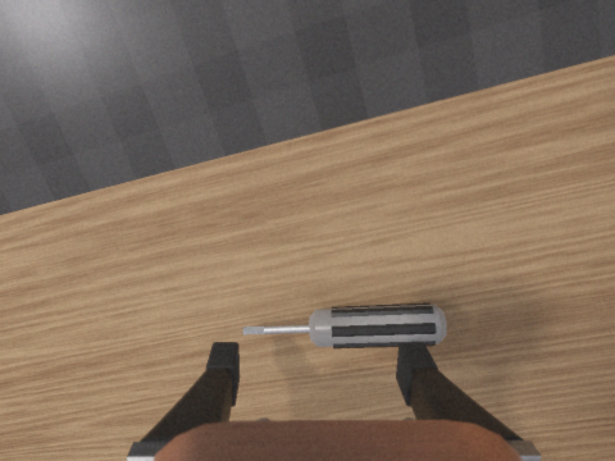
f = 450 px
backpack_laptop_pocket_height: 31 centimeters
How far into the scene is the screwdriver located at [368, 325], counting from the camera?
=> About 19.1 centimeters.
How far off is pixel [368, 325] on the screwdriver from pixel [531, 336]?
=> About 7.7 centimeters.
